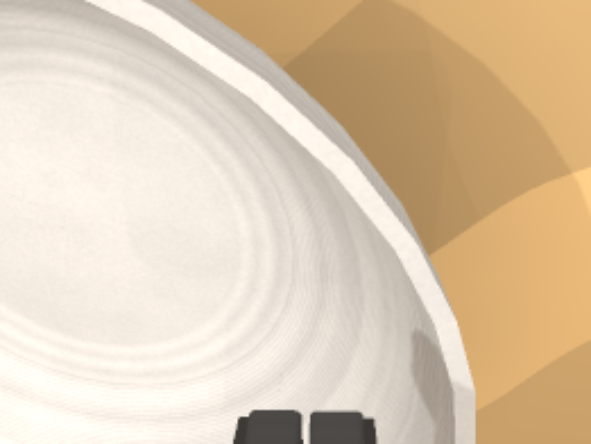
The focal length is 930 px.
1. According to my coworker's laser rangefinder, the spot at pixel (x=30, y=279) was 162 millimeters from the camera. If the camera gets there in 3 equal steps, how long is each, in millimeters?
54
